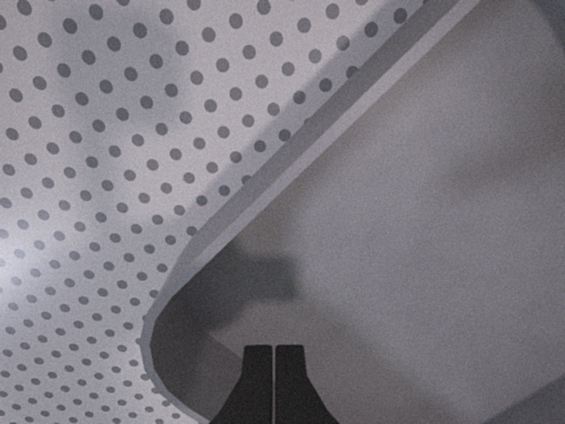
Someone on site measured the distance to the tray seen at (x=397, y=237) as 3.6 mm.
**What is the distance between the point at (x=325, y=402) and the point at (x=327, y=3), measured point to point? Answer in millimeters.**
196 mm.

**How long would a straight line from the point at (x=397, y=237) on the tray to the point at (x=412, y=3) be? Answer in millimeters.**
92 mm.

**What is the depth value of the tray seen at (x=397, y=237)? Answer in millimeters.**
About 147 mm, going by the photo. Is 3.6 mm a typo?

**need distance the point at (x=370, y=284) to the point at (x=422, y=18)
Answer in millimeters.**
111 mm.

